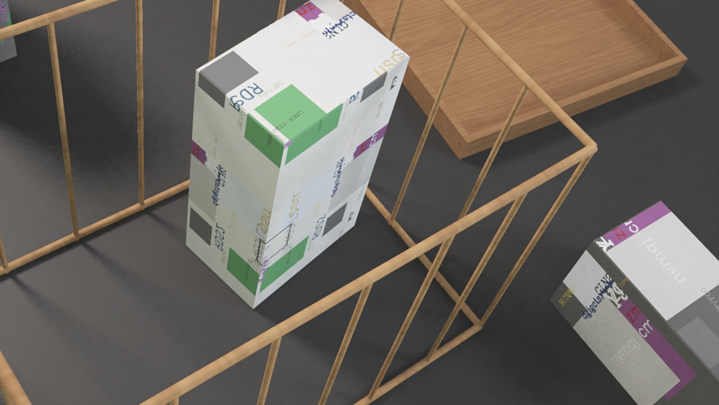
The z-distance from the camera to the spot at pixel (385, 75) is 46.7 cm.
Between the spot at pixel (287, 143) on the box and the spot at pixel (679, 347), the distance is 26 cm.
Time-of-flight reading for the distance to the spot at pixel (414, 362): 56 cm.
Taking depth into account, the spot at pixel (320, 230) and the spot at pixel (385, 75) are 12.8 cm apart.
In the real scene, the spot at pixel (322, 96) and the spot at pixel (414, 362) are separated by 19.4 cm, point to point.
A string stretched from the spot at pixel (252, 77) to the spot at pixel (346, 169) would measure 9.5 cm.
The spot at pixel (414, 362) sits 56 cm from the camera.
